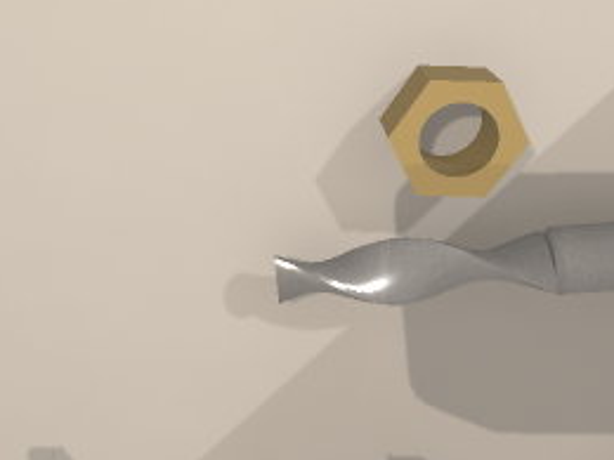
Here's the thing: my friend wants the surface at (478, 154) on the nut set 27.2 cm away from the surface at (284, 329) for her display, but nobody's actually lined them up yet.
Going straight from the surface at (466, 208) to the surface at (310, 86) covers 3.6 cm.
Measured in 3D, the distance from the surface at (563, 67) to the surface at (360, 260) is 4.7 cm.
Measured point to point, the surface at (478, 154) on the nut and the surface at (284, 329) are 4.9 cm apart.
